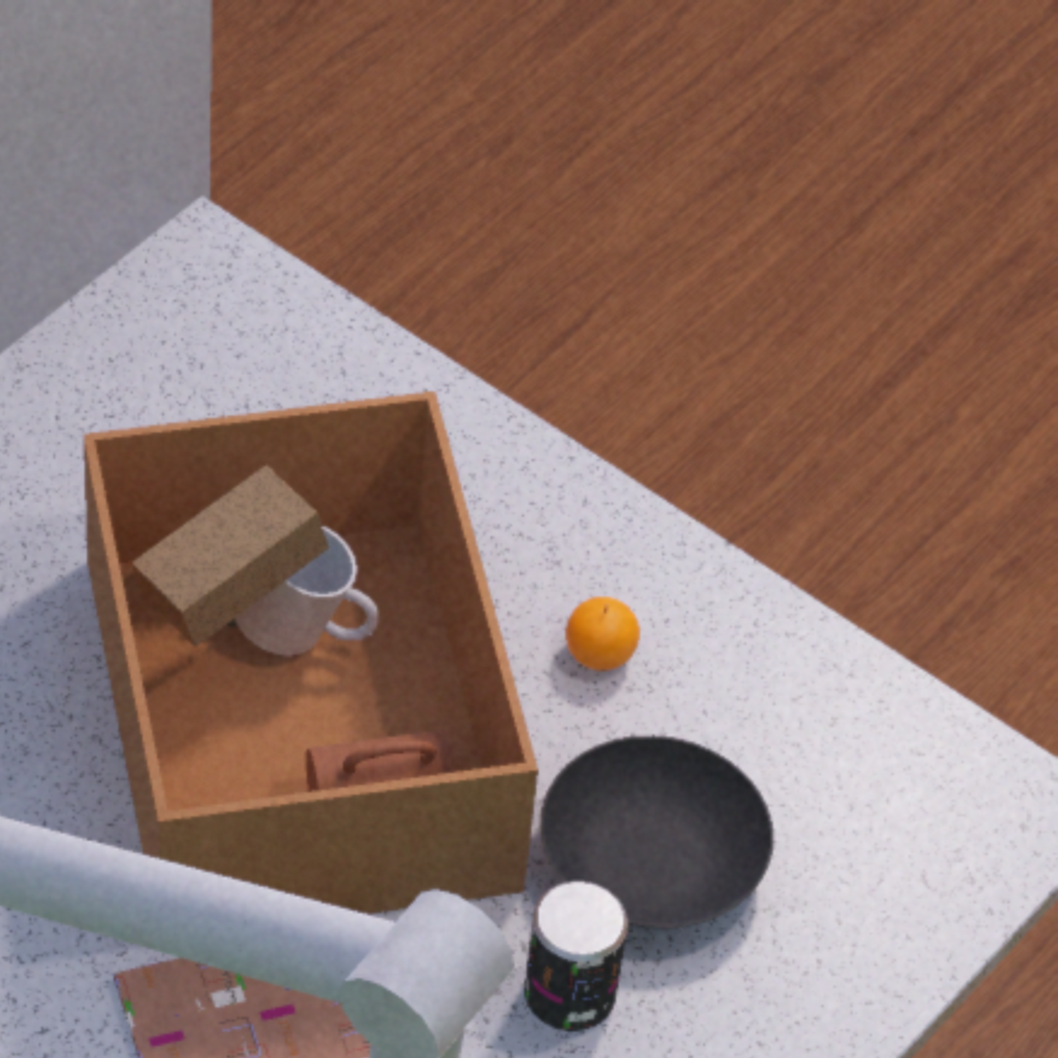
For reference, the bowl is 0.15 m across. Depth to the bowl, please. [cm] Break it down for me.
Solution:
True span = 15.0 cm (from the question)
Edges: (563, 769), (753, 888)
Span in pixels = sqrt((753 - 563)**2 + (888 - 769)**2) = 224 px
Focal length ~ 3900 px
Depth = focal length * true span / span in pixels = 3900 * 15.0 / 224 = 261.2 cm
